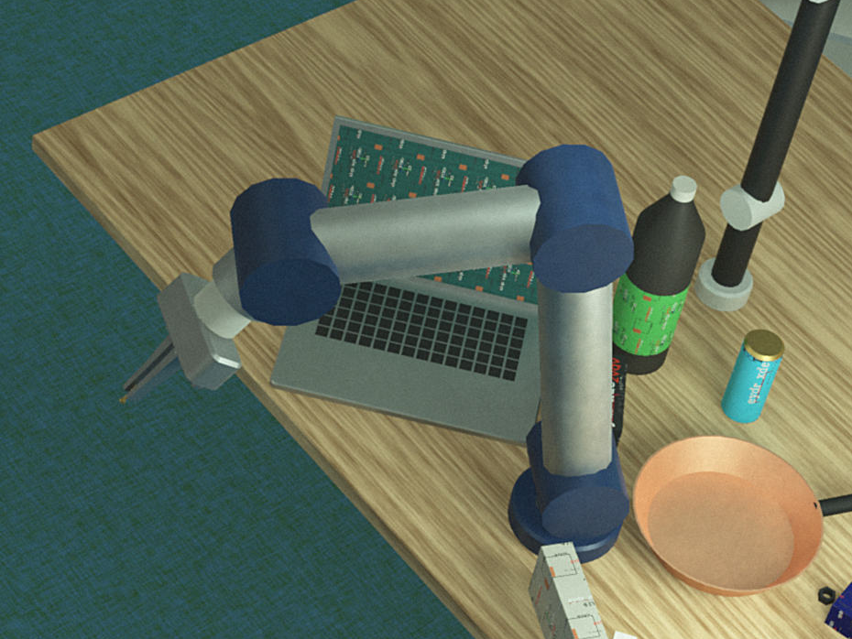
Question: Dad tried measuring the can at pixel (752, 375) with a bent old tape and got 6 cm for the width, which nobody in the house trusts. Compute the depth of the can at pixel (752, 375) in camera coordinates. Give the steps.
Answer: Real size: about 5.1 cm
Endpoints: (733, 369), (771, 383)
Apparent size = sqrt((771 - 733)^2 + (383 - 369)^2) = 40 px
Focal length: about 2330 px
Distance = focal length * real size / apparent size = 2330 * 5.1 / 40 = 297.1 cm
